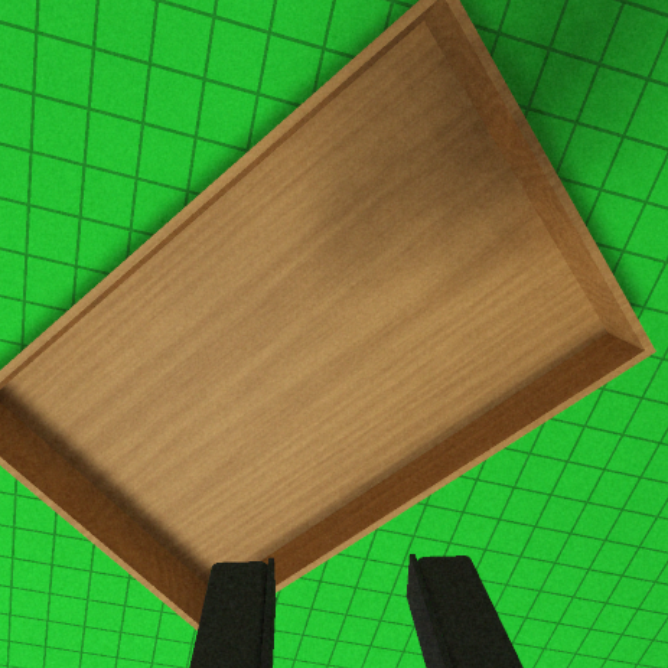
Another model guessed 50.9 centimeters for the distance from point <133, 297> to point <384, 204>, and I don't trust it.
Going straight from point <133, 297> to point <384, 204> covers 12.6 centimeters.
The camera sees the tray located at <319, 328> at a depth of 23.3 centimeters.
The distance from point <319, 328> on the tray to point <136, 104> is 12.7 centimeters.
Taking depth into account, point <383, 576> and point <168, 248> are 22.9 centimeters apart.
